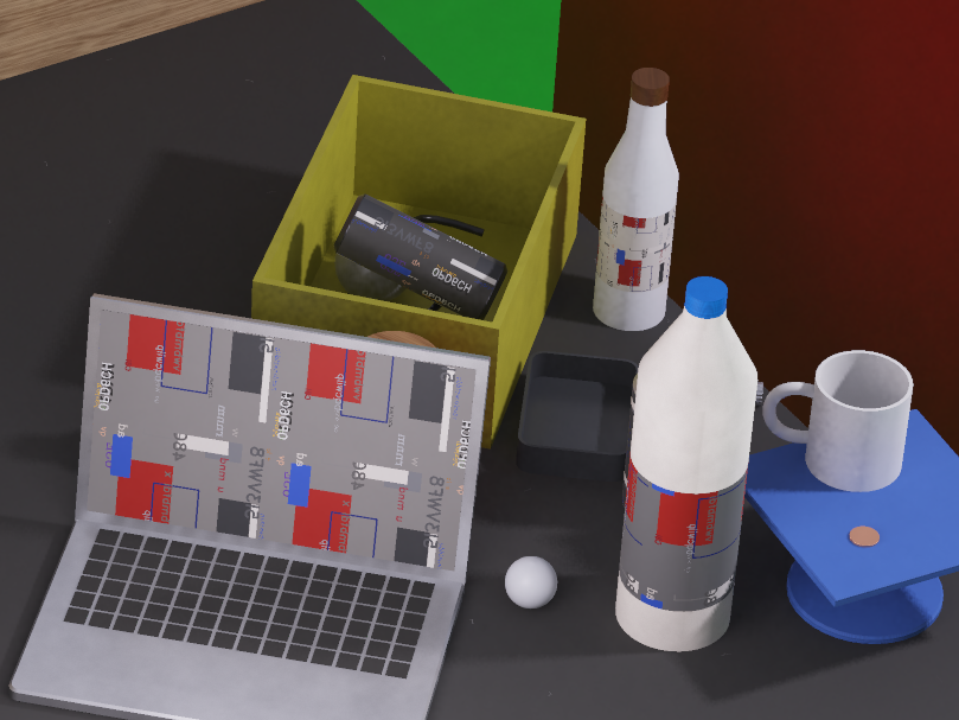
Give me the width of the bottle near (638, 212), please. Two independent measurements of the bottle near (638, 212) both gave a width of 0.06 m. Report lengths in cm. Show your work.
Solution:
True size ≈ 6.0 cm (from the question)
Answer: 6.0 cm
